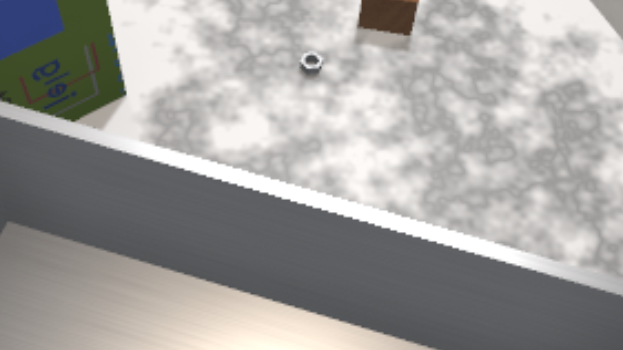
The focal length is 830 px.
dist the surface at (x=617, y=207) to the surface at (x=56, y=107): 253 mm
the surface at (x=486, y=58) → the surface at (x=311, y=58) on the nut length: 88 mm
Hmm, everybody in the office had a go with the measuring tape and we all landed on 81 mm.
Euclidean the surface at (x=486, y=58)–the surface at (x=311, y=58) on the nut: 81 mm
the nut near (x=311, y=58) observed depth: 373 mm
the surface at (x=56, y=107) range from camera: 335 mm
